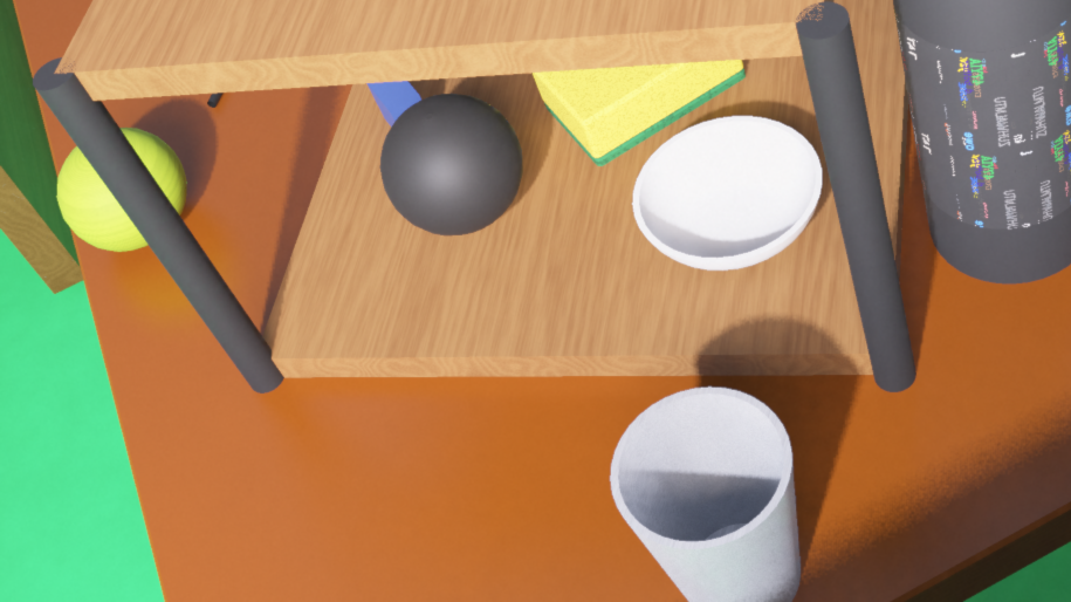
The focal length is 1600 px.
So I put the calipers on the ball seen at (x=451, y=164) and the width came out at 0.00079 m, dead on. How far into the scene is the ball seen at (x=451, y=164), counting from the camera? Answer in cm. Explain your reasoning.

0.00079 m can't be right, so I'll go by the picture.
Real size ≈ 6.9 cm
Edge pixels: (380, 164), (522, 164)
Size in the image = 522 - 380 = 142 px
Distance = focal length × real size / size in the image = 1600 × 6.9 / 142 = 77.7 cm
